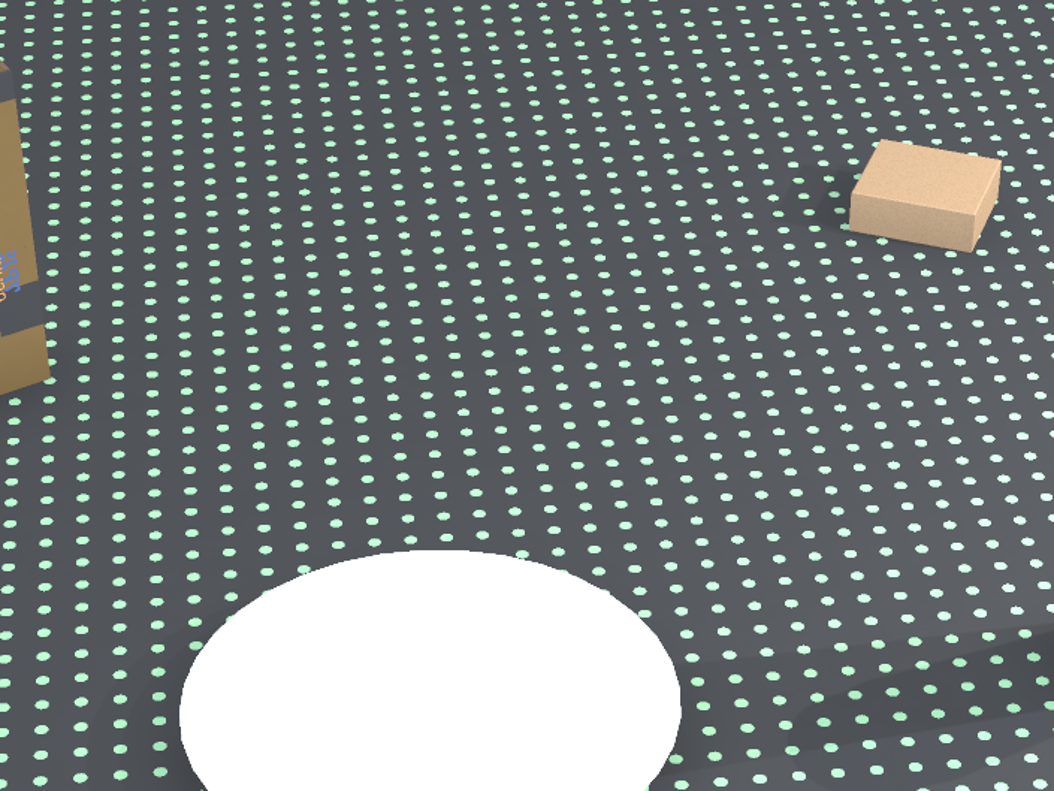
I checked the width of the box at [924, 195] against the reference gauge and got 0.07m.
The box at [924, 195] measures 0.07m across.
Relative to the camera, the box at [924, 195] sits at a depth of 1.6m.
